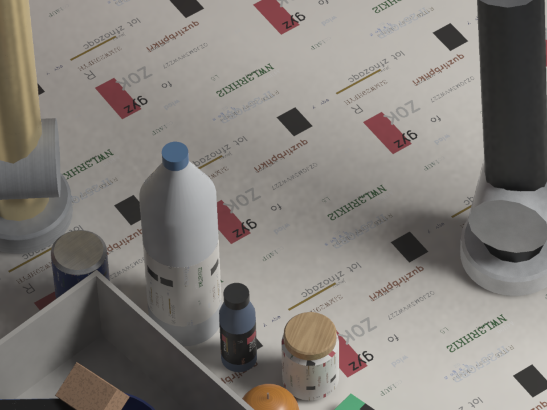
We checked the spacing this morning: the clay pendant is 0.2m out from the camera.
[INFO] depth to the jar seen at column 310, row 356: 3.6m
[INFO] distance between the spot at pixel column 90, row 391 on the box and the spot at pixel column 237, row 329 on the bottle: 0.2m
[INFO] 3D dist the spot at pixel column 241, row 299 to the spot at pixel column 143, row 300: 0.2m
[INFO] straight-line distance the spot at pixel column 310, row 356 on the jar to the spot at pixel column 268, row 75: 0.5m
